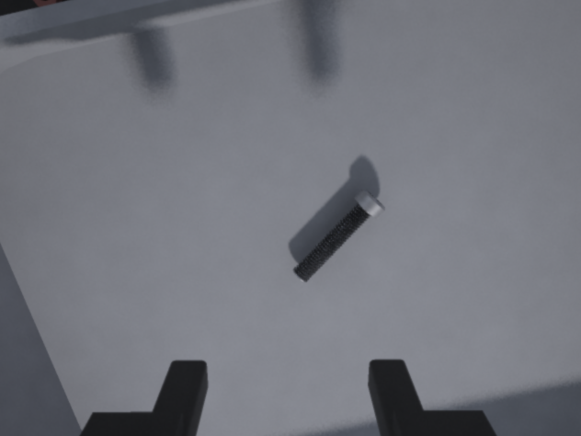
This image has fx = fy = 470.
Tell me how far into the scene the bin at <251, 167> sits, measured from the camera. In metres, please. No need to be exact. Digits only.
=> 0.18
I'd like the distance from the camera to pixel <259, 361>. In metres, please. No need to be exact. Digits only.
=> 0.21
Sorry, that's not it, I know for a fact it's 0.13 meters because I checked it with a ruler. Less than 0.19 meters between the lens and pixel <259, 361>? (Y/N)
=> Y
